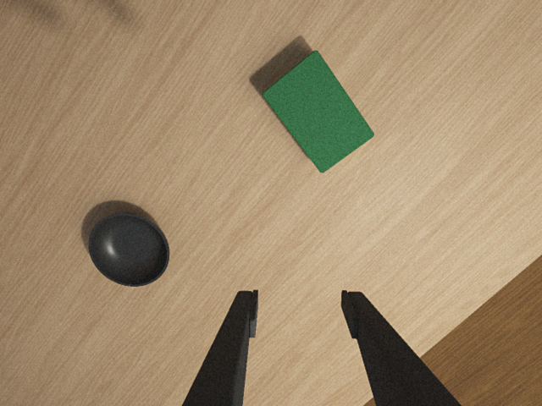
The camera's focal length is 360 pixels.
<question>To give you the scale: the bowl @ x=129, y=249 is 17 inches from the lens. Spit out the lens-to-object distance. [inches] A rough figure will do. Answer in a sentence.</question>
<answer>No need to estimate: it's 17 inches.</answer>
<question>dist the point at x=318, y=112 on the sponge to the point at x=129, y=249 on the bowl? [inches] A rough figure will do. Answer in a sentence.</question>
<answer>It comes to 11 inches.</answer>
